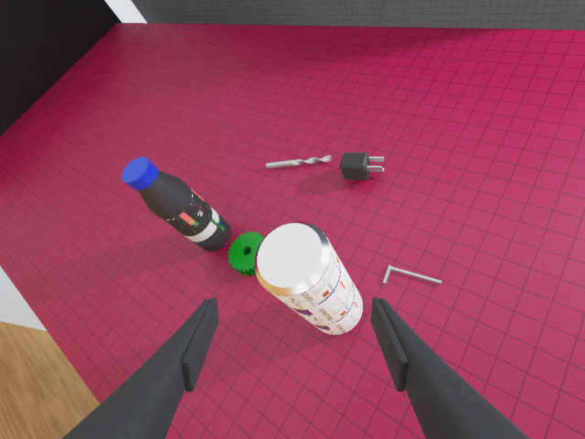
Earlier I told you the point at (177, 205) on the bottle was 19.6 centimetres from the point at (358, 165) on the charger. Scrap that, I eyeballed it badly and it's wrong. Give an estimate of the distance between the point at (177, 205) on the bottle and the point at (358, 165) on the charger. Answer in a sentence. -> The straight-line distance between the point at (177, 205) on the bottle and the point at (358, 165) on the charger is 19.8 centimetres.
